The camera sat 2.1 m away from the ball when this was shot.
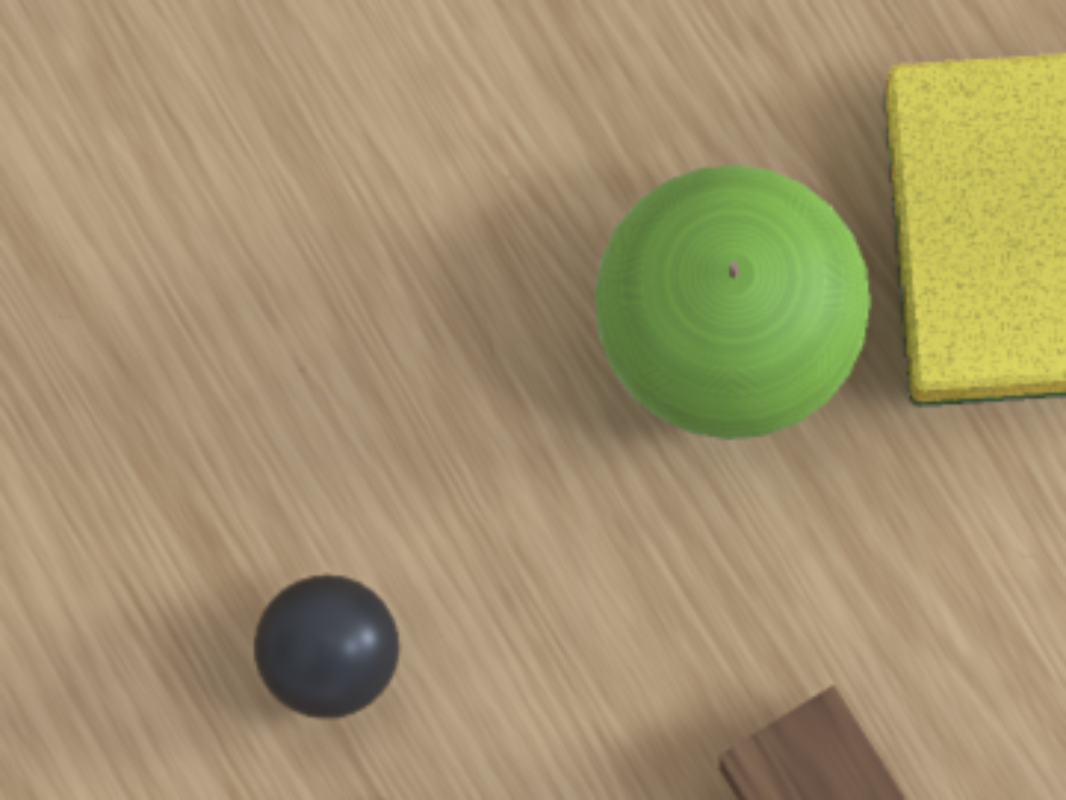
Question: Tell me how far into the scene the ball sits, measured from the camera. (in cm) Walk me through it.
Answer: Depth ≈ 210.0 cm (from the question)
No estimate is needed, so the answer is 210.0 cm.
